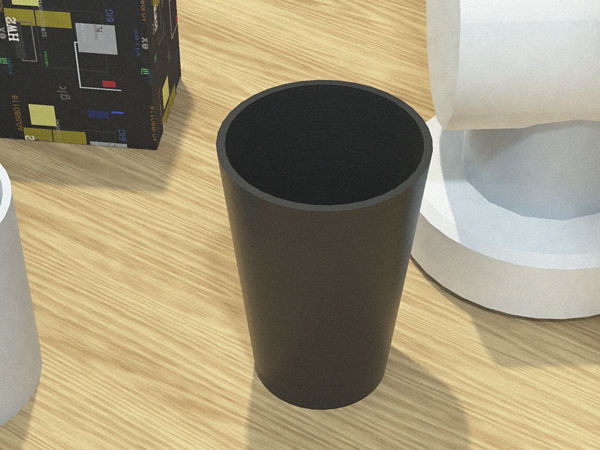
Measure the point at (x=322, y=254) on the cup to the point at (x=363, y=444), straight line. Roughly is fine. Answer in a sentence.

As the crow flies, the point at (x=322, y=254) on the cup to the point at (x=363, y=444) is 0.09 meters.

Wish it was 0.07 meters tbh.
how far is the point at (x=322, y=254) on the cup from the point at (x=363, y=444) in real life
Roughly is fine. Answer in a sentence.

The straight-line distance between the point at (x=322, y=254) on the cup and the point at (x=363, y=444) is 0.09 meters.

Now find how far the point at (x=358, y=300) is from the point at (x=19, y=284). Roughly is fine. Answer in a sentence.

Taking depth into account, the point at (x=19, y=284) and the point at (x=358, y=300) are 0.12 meters apart.

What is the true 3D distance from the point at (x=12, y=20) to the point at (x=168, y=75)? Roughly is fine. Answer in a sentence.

In the real scene, the point at (x=12, y=20) and the point at (x=168, y=75) are separated by 0.08 meters, point to point.

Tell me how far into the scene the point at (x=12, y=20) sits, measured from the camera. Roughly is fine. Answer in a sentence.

The point at (x=12, y=20) has a depth from the camera of 0.59 meters.

